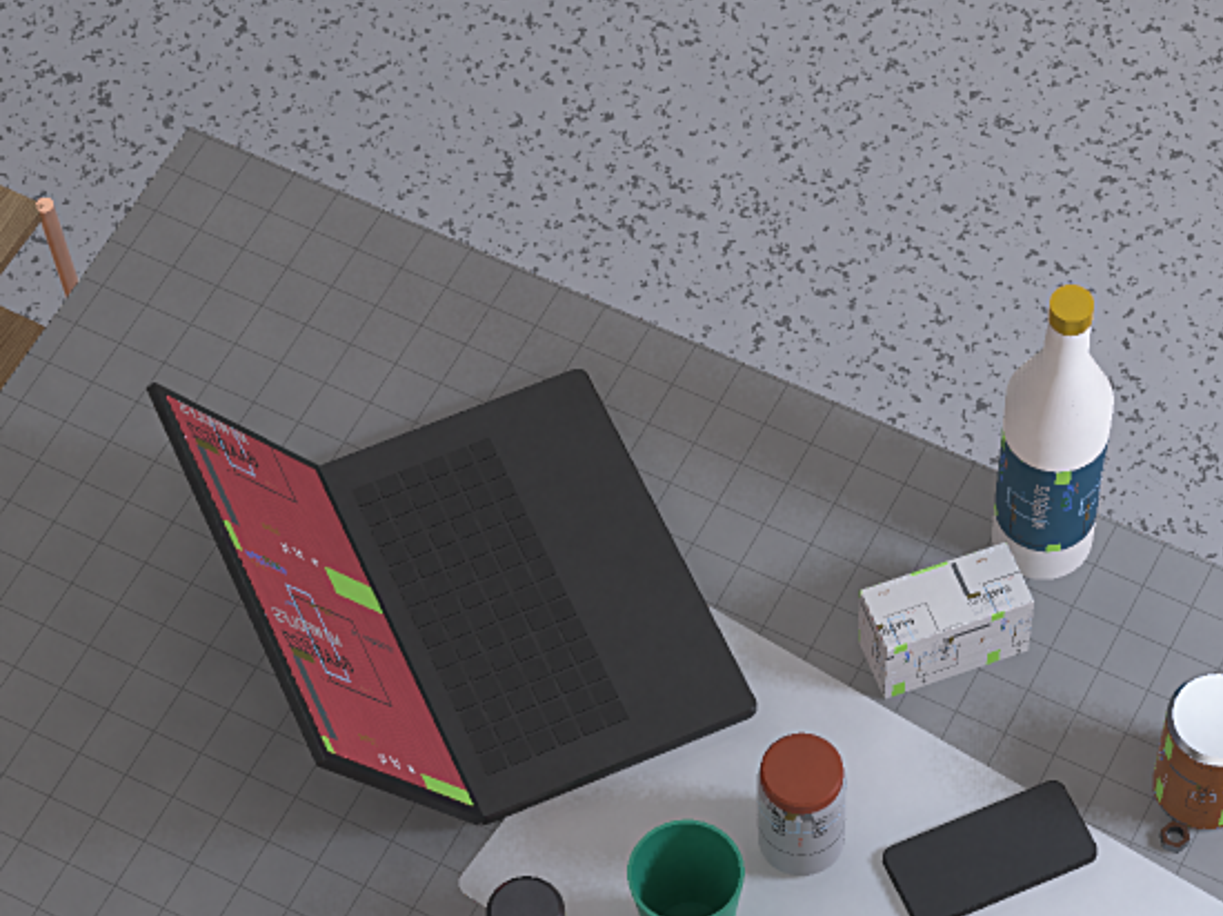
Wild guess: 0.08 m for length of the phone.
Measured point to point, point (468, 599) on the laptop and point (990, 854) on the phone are 0.43 m apart.
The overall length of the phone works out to 0.14 m.
